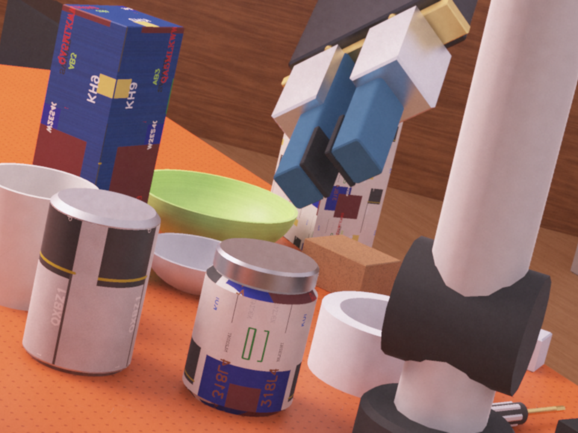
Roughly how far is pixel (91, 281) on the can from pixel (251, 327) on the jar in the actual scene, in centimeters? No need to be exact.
11 centimetres
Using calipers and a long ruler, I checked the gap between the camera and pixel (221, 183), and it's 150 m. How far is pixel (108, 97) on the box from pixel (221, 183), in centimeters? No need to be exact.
27 centimetres
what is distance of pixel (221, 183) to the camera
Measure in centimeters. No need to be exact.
That 150 m doesn't fit this picture. I'd estimate 151 centimetres.
